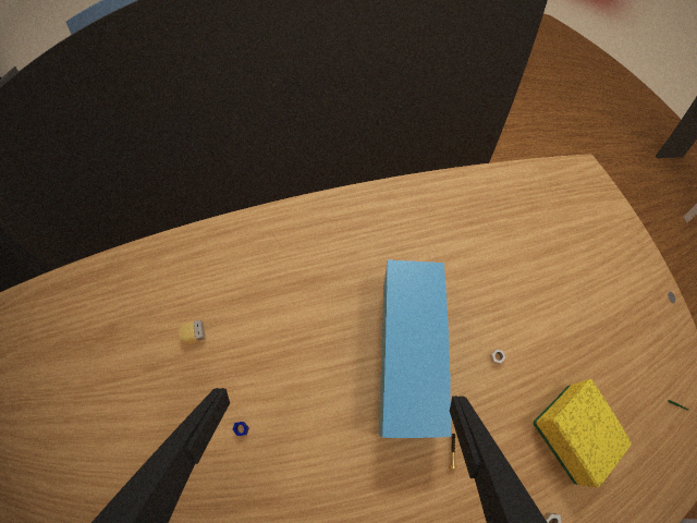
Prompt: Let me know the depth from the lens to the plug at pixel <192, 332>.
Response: Approximately 28.6 cm.

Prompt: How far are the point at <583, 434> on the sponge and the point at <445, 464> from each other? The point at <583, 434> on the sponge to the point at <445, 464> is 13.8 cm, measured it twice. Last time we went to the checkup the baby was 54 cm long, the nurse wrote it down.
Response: 13.8 cm.

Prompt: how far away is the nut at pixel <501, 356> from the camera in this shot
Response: Approximately 29.2 cm.

